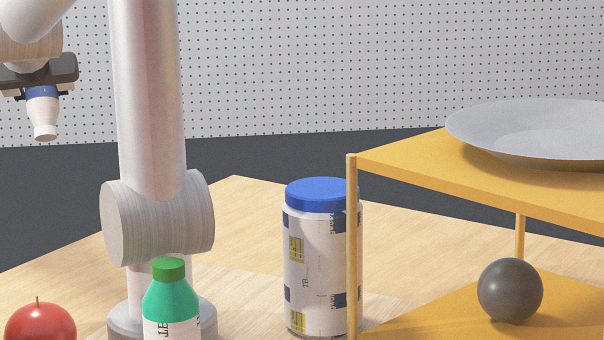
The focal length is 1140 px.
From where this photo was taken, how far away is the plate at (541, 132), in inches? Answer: 44.2 in.
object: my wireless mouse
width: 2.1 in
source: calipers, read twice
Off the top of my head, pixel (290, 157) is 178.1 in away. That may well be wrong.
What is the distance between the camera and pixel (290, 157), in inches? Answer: 167.5 in.
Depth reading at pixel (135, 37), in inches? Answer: 40.6 in.
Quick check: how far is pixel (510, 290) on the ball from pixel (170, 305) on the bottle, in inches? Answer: 13.2 in.
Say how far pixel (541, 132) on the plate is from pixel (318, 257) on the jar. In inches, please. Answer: 10 in.
